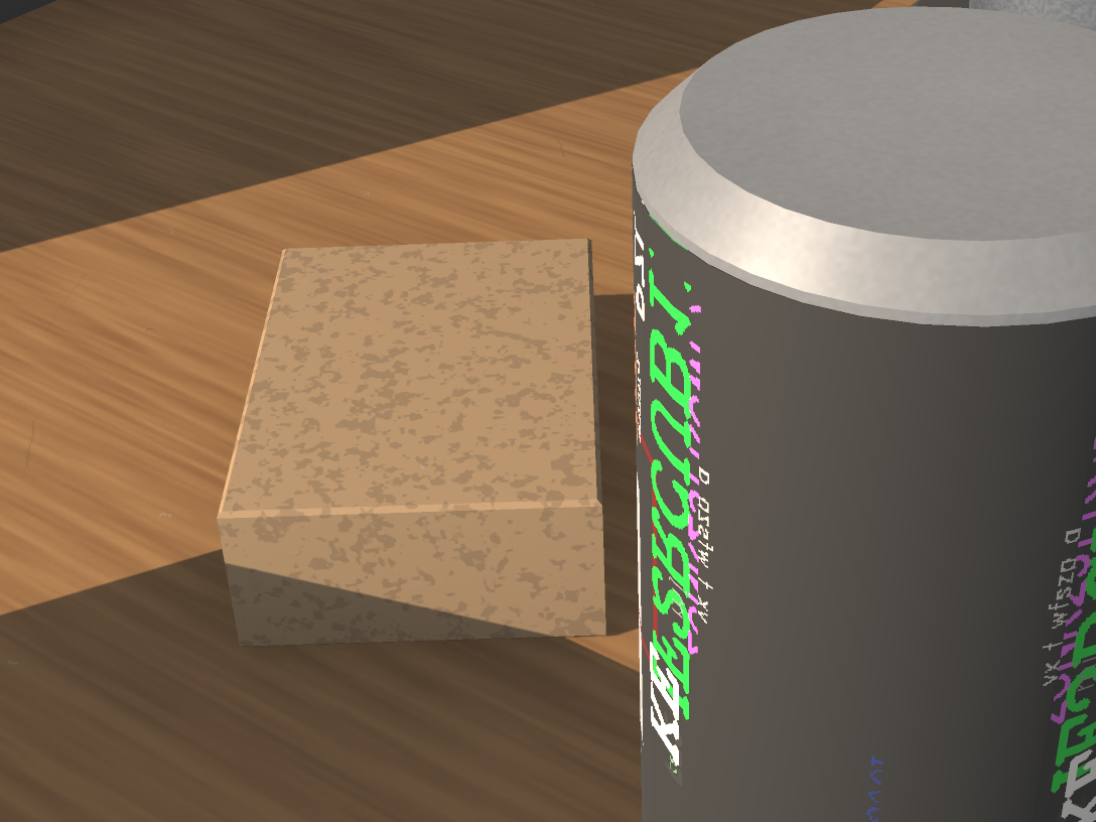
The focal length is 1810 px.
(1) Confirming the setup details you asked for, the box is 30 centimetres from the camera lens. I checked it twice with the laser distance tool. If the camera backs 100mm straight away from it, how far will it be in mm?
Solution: 400mm.
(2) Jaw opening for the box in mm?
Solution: About 61mm.
